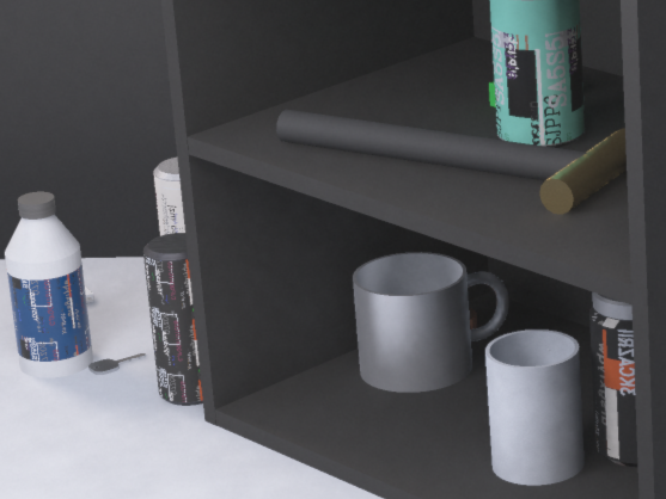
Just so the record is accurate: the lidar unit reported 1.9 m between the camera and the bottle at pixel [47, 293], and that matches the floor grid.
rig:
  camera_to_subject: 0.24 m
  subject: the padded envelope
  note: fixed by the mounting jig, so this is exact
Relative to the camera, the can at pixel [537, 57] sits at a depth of 1.67 m.
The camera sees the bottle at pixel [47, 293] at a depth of 1.9 m.
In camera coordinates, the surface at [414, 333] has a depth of 1.81 m.
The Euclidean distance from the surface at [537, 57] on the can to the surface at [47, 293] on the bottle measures 0.41 m.
